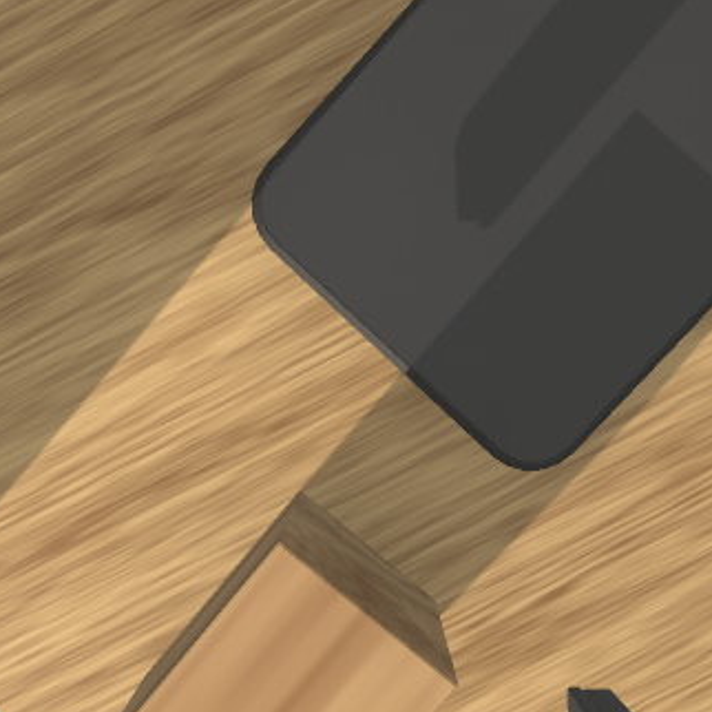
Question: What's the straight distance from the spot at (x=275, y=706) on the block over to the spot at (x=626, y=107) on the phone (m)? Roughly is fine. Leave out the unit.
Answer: 0.12

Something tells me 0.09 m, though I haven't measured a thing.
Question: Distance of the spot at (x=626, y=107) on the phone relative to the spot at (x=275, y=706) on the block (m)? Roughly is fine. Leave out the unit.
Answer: 0.12

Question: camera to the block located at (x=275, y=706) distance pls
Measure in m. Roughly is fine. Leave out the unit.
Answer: 0.15

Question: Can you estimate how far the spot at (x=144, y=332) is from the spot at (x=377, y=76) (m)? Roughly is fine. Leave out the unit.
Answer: 0.06

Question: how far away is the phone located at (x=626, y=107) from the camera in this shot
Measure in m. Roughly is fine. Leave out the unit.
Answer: 0.19

